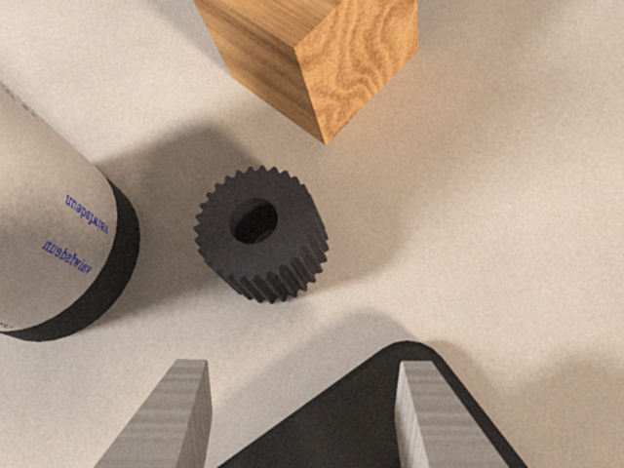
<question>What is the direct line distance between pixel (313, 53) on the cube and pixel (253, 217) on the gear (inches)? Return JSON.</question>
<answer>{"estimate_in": 1.9}</answer>
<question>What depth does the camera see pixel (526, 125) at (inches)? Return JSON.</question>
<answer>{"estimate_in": 6.7}</answer>
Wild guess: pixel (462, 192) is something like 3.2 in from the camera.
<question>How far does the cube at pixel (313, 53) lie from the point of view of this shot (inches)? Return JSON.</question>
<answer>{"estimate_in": 5.8}</answer>
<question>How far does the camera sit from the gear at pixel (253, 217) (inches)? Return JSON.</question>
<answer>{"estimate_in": 6.4}</answer>
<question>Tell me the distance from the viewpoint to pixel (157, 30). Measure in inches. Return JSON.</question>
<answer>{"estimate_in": 8.5}</answer>
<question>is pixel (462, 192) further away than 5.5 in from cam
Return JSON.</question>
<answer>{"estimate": true}</answer>
